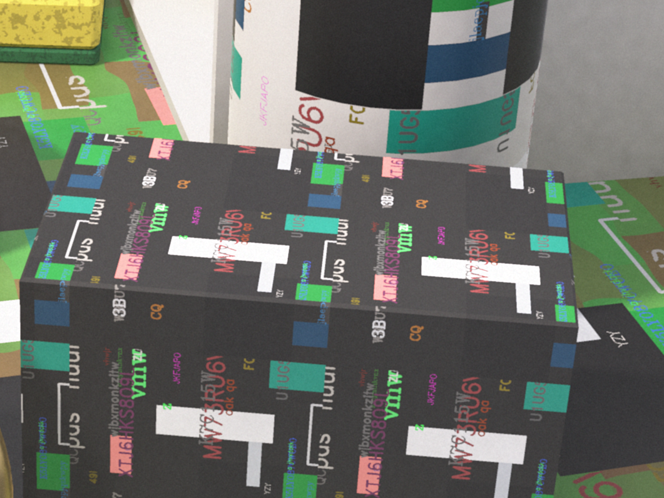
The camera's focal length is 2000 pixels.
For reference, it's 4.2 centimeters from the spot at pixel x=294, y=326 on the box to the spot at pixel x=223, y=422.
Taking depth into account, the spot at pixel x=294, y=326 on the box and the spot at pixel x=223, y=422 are 4.2 centimeters apart.
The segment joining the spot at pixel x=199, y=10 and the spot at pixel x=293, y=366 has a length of 42.9 centimeters.
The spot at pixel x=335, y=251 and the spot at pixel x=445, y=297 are 4 centimeters apart.
